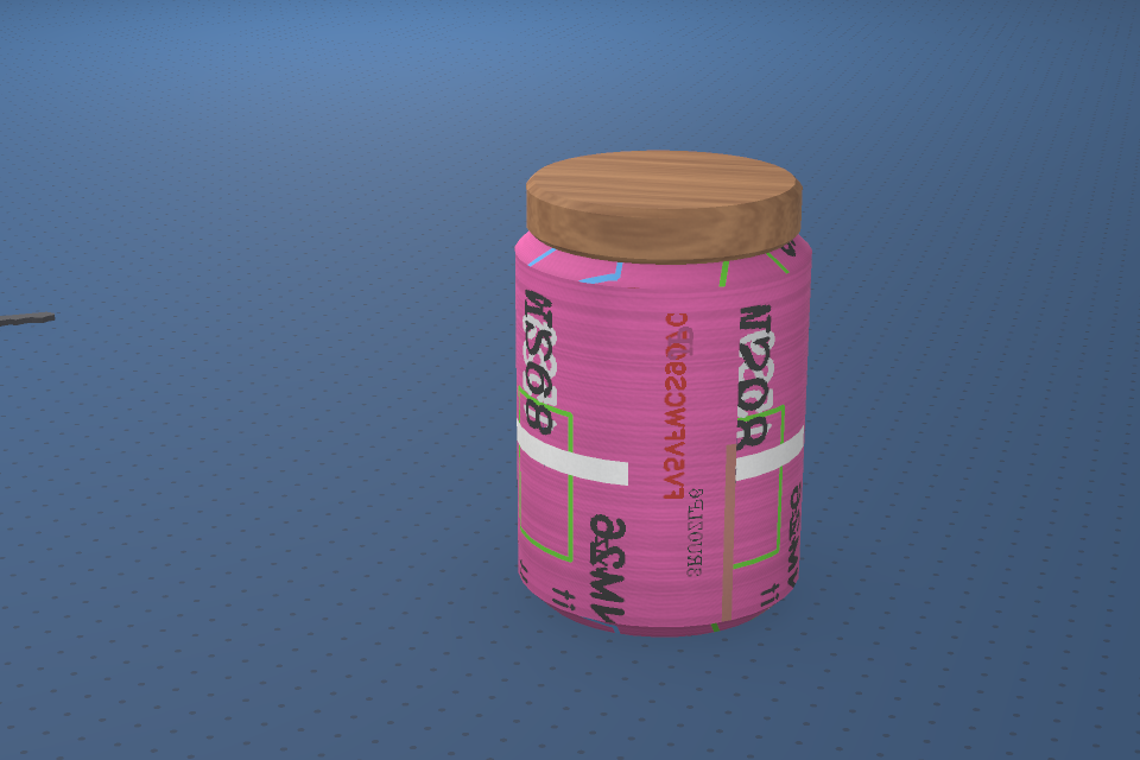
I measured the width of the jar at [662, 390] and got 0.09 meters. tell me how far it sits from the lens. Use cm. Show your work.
True span ≈ 9.0 cm (as stated)
Opposite edges: (517, 394), (805, 394)
Span in pixels = 805 − 517 = 288 px
Focal length ≈ 1940 px
Distance from the camera = focal length × true span / span in pixels = 1940 × 9.0 / 288 = 60.6 cm
